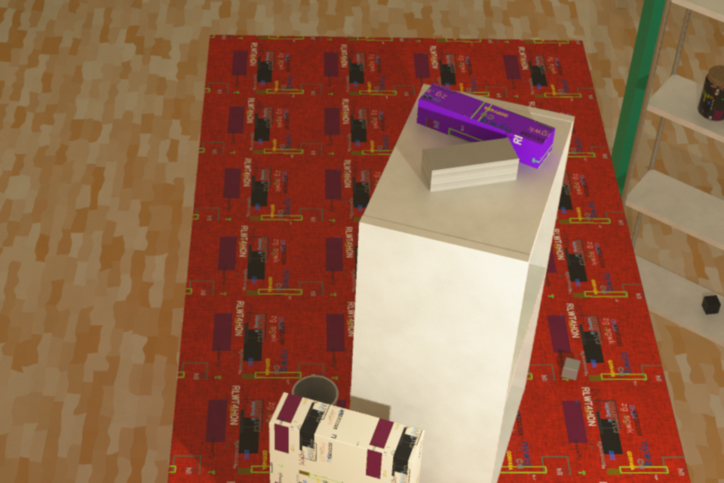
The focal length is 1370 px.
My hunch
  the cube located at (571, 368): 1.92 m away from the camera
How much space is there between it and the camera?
About 2.24 m.
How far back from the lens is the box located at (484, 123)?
I'd say 1.77 m.
